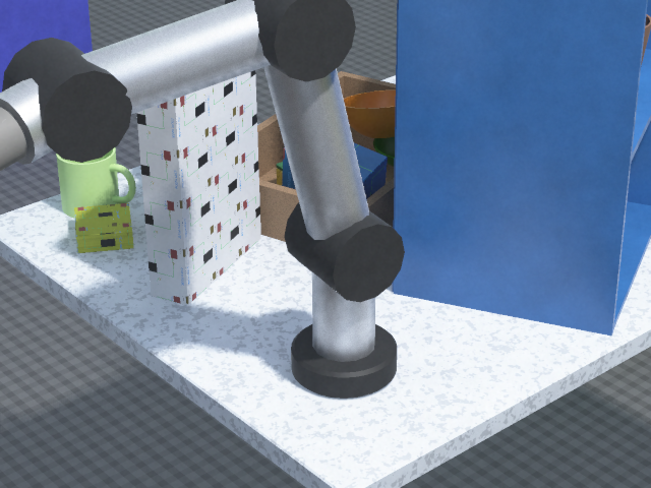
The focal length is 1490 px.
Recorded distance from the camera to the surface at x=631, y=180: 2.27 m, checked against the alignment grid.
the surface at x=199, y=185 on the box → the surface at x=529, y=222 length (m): 0.44
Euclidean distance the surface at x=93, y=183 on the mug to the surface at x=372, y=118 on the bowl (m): 0.45
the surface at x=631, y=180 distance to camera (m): 2.27
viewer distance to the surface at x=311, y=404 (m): 1.85
